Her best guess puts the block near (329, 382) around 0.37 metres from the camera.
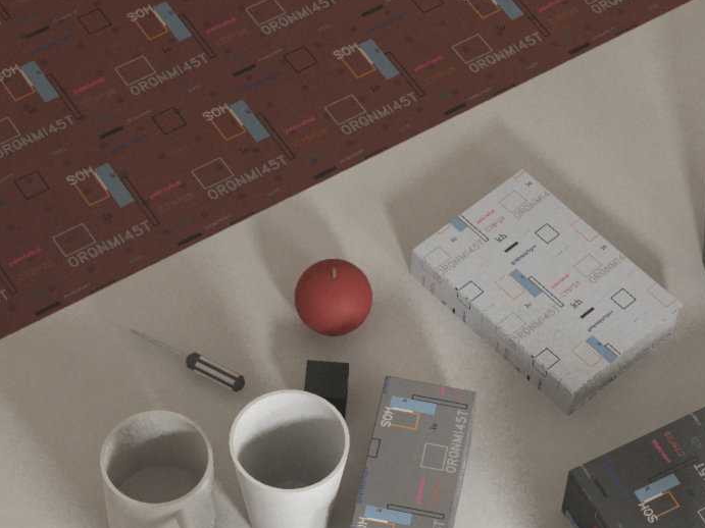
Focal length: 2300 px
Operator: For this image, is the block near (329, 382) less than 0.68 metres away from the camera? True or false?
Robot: False.
